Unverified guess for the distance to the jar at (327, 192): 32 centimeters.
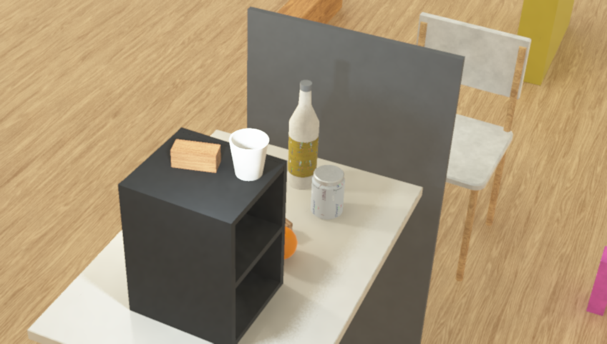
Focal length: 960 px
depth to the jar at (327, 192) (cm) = 236
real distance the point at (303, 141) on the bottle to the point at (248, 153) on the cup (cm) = 54
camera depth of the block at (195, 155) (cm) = 195
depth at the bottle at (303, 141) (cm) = 242
